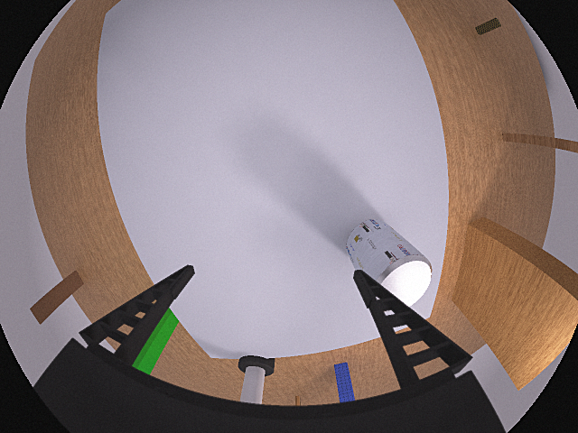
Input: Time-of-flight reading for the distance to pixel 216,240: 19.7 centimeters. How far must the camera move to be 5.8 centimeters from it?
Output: 13.9 centimeters.
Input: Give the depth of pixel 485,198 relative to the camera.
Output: About 75.9 centimeters.
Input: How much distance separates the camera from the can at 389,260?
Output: About 11.8 centimeters.
